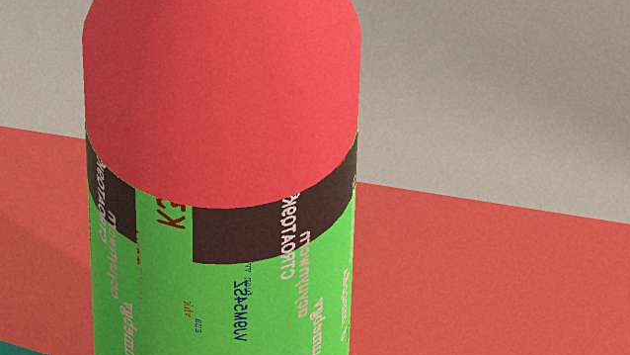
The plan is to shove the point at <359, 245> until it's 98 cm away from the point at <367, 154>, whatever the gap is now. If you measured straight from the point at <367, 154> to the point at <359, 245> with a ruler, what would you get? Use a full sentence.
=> The Euclidean distance from the point at <367, 154> to the point at <359, 245> measures 132.3 cm.
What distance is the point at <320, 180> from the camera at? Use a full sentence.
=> The depth at the point at <320, 180> is 62.8 cm.
